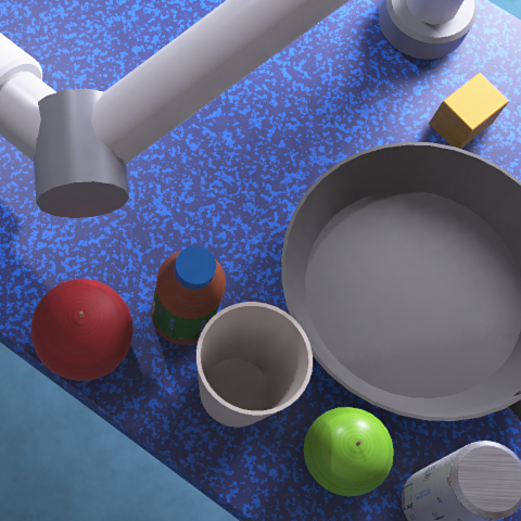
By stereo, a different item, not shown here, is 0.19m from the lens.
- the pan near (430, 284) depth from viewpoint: 0.914m
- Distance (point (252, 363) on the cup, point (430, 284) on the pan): 0.17m
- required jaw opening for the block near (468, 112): 0.042m
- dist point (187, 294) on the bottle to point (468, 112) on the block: 0.319m
